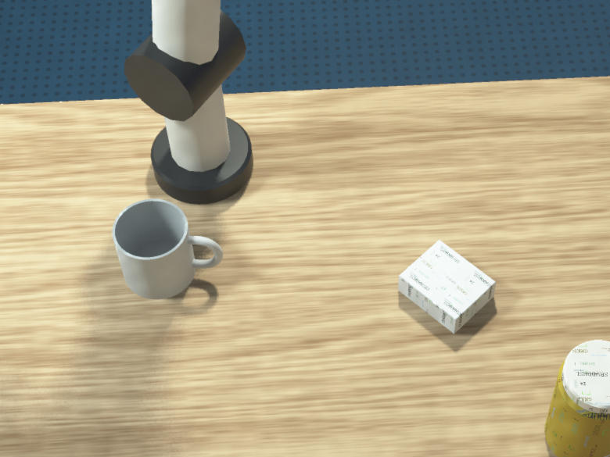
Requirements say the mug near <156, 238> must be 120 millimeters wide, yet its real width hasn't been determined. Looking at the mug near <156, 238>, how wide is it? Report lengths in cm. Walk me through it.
Depth ≈ 140.0 cm
Endpoints: (123, 272), (187, 224)
Apparent size = √((187 − 123)² + (272 − 224)²) = 80 px
Focal length ≈ 1240 px
Real size = depth × apparent size ÷ focal length = 140.0 × 80 ÷ 1240 = 9.0 cm
